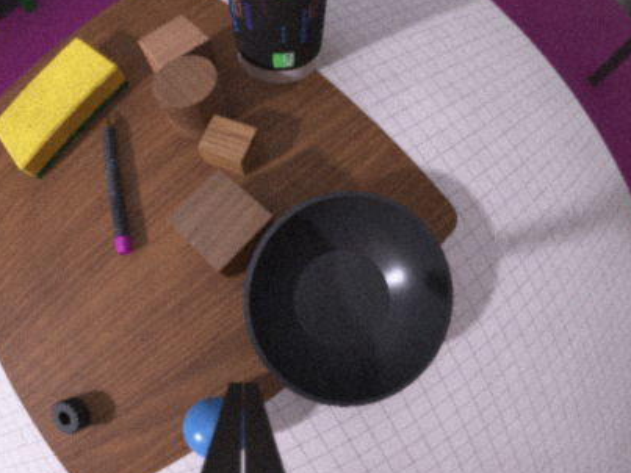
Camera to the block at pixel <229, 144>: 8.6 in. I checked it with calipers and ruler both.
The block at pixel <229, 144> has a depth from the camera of 8.6 in.
